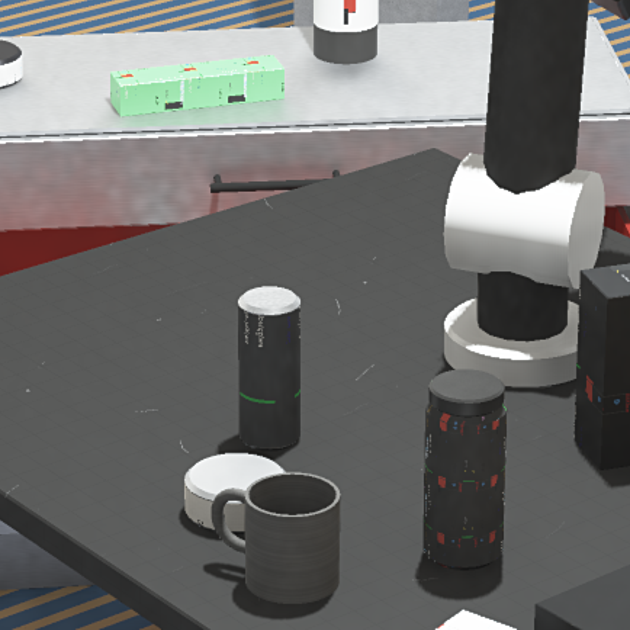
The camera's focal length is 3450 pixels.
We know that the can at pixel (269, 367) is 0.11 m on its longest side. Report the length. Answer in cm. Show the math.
Physical span = 11.0 cm (your figure)
No estimate is needed, so the answer is 11.0 cm.
